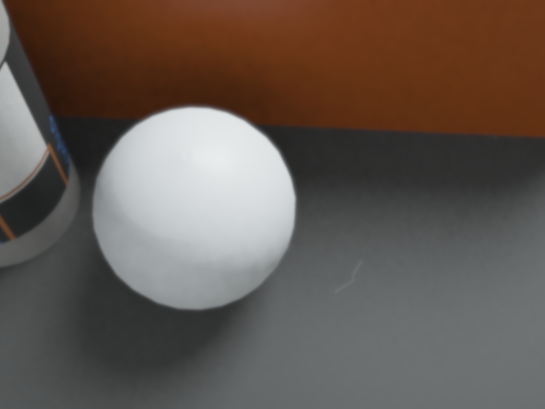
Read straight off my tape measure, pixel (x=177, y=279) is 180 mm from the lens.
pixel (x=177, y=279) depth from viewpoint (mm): 180
